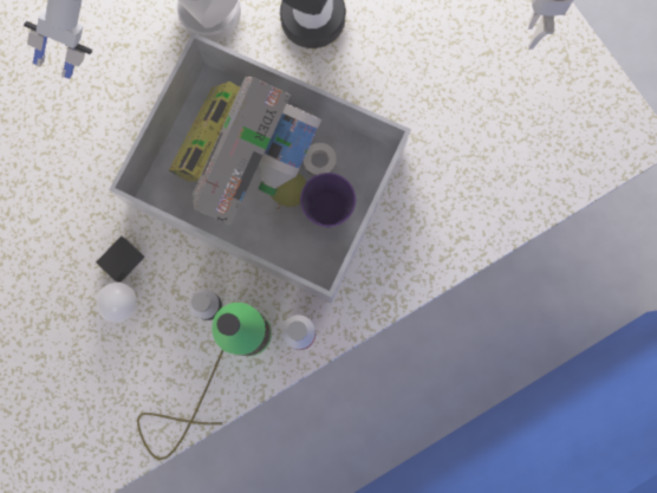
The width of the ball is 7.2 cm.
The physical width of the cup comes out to 10.3 cm.
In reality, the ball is 7.2 cm wide.
